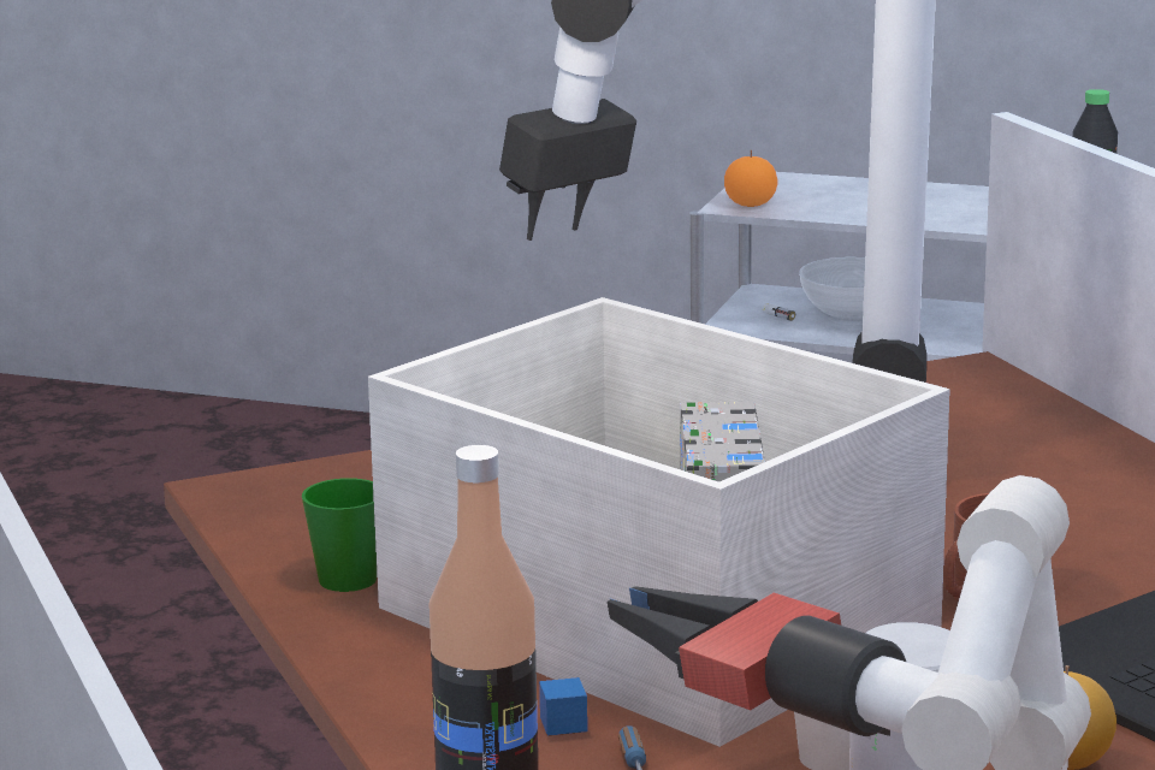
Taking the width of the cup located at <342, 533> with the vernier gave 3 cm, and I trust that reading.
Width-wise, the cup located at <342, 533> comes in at 3 cm.
